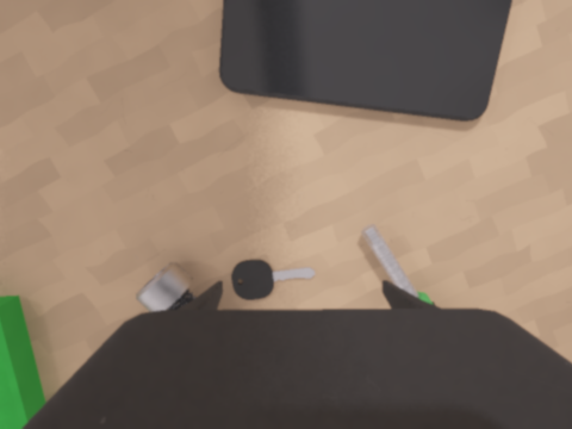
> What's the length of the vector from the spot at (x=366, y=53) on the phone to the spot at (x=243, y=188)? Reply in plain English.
~10.6 cm
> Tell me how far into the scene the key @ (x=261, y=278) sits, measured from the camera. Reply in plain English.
21.9 cm or so.
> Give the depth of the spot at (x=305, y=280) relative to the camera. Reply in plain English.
It's roughly 22.2 cm from the lens.
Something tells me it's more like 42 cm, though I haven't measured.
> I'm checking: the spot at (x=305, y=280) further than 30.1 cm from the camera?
No
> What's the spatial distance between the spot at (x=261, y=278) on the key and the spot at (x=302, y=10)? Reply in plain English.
About 16 cm.
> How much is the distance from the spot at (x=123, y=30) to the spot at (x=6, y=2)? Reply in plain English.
Straight line: 6.4 cm.
